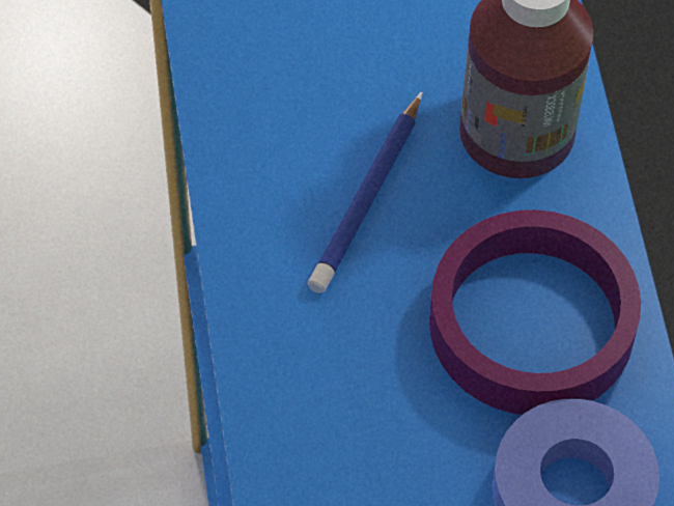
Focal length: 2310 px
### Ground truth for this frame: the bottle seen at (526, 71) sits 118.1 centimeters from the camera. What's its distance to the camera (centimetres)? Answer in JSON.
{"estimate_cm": 118.1}

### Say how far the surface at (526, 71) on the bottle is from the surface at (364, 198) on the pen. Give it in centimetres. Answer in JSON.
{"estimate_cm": 12}

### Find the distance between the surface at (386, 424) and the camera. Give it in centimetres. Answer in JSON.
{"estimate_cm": 118.4}

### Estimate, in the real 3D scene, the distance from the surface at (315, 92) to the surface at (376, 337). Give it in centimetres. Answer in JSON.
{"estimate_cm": 15.9}

